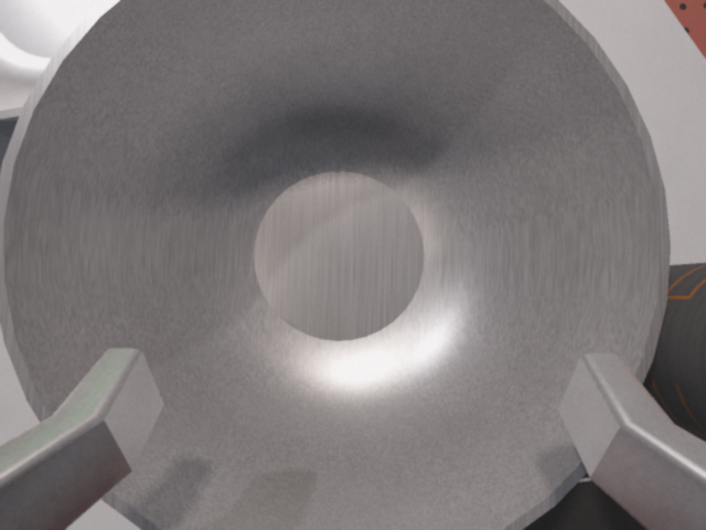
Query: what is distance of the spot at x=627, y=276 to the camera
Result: 127 mm
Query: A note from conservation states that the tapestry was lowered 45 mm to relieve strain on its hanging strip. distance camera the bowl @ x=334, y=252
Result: 183 mm
